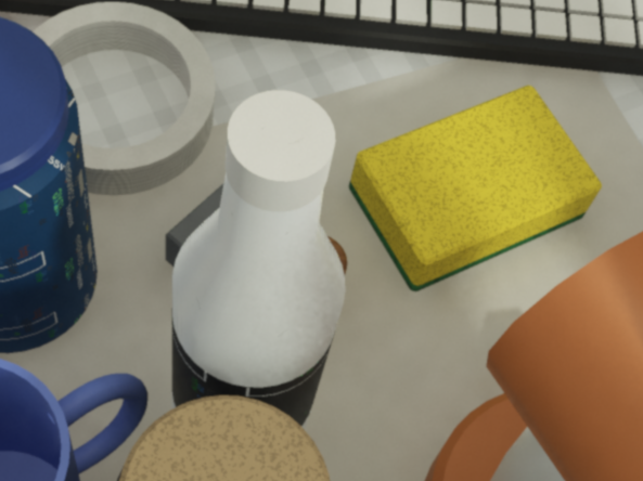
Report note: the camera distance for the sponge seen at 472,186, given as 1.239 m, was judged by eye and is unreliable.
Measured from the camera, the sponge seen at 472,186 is 0.563 m away.
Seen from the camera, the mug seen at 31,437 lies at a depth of 0.482 m.
